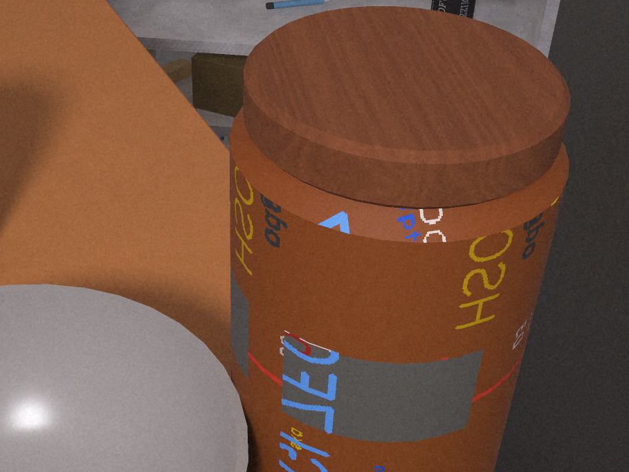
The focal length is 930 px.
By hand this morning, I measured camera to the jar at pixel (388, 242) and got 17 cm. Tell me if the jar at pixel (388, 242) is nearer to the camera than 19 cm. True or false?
true

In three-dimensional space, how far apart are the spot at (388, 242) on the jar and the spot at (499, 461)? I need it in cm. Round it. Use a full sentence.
The distance from the spot at (388, 242) on the jar to the spot at (499, 461) is 97 cm.

